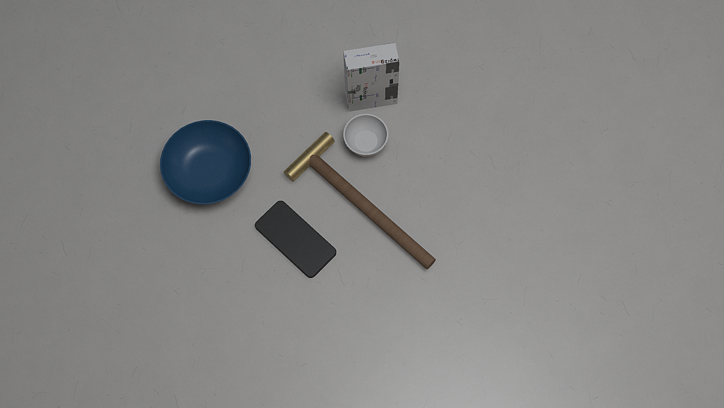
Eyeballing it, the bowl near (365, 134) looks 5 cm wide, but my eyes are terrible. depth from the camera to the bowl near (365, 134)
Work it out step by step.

Real size: about 8.4 cm
Opposite edges: (343, 135), (388, 135)
Size in the image = 388 - 343 = 45 px
Focal length: about 1050 px
Depth = focal length * real size / size in the image = 1050 * 8.4 / 45 = 196.0 cm
